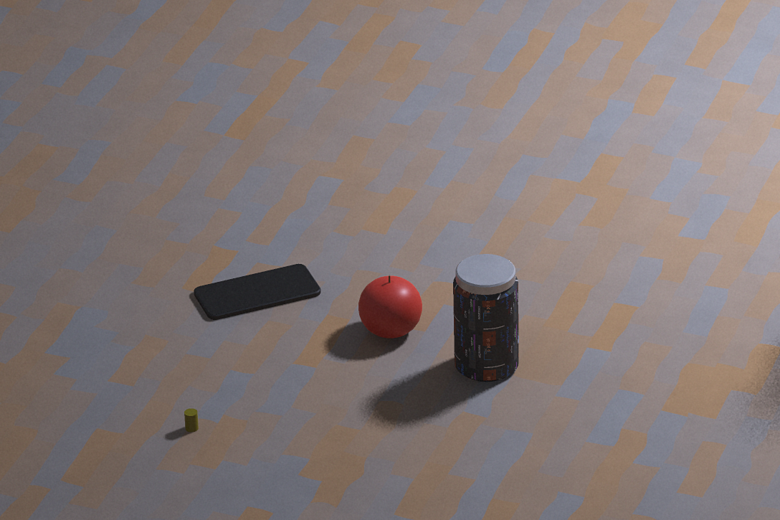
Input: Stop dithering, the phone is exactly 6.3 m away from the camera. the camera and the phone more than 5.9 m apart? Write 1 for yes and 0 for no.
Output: 1
